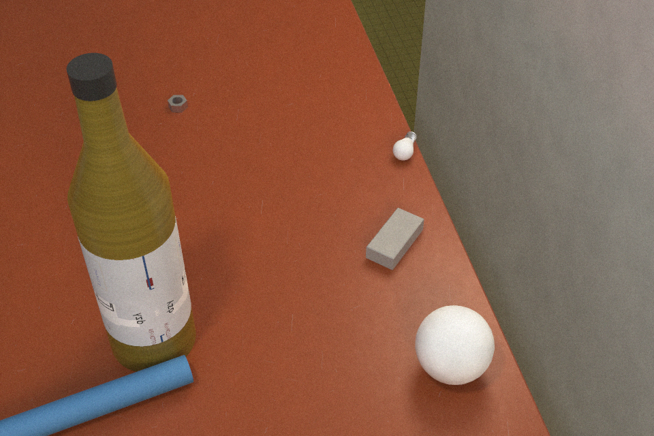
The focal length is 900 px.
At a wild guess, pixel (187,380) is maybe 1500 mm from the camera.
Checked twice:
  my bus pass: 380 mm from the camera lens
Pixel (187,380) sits 765 mm from the camera.
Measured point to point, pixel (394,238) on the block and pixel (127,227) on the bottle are 303 mm apart.
